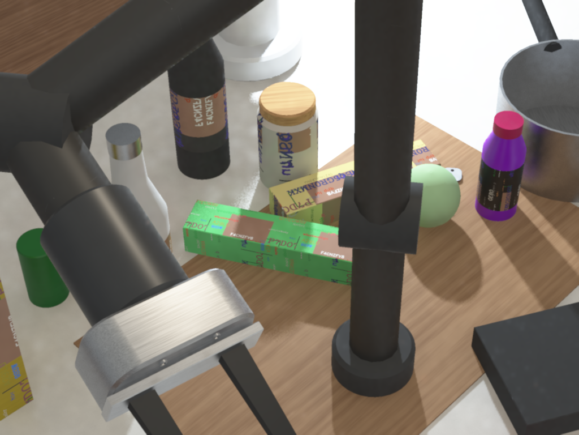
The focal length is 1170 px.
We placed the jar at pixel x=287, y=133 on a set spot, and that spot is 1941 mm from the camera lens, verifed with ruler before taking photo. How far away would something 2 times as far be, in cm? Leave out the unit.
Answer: 388.2
